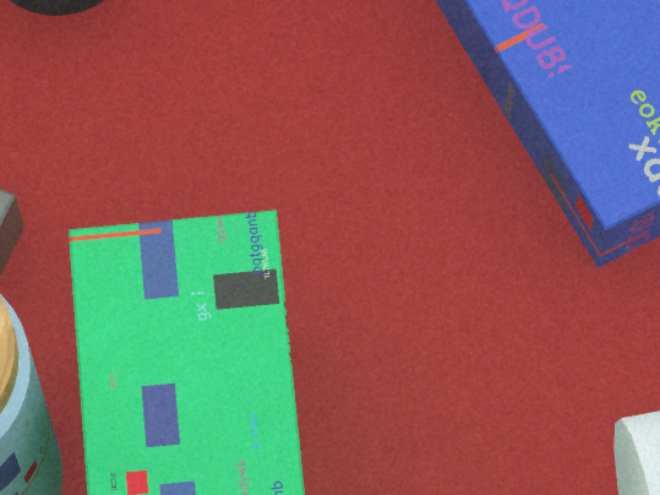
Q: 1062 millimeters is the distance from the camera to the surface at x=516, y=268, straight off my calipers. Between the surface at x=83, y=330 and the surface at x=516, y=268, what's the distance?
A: 186 millimeters
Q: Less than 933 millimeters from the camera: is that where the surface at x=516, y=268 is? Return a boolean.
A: False
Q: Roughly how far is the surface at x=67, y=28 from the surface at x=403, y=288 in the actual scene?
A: 156 millimeters
